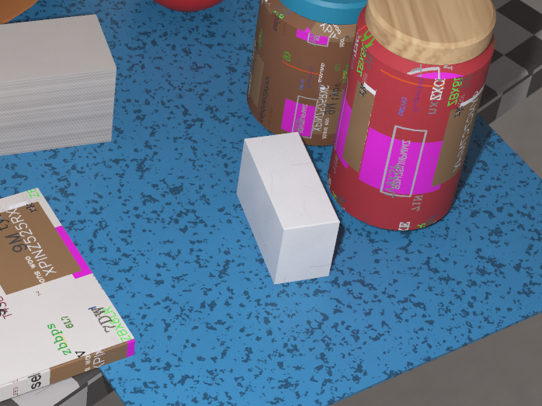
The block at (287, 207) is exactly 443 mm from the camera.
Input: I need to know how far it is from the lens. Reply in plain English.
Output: The distance from the camera to the block at (287, 207) is 443 mm.
